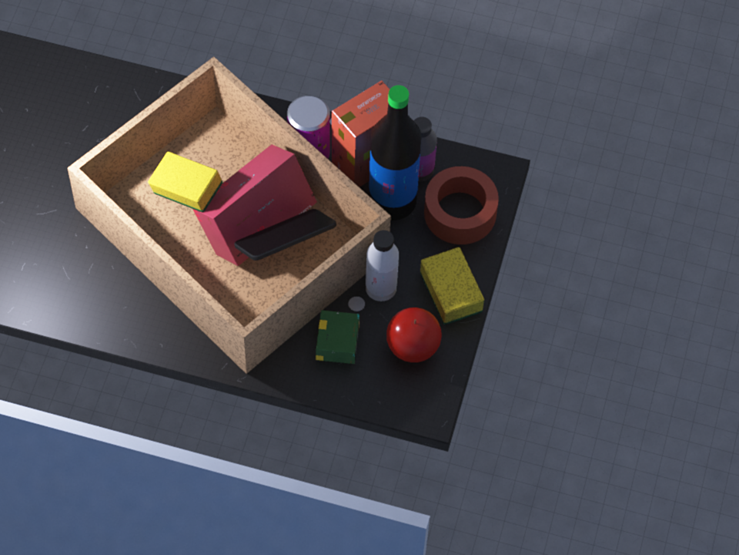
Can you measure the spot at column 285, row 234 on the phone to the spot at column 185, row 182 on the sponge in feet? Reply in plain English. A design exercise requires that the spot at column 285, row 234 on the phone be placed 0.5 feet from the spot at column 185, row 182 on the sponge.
Roughly 0.6 feet.

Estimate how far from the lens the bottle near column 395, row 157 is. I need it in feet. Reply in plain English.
It's 10.3 feet away.

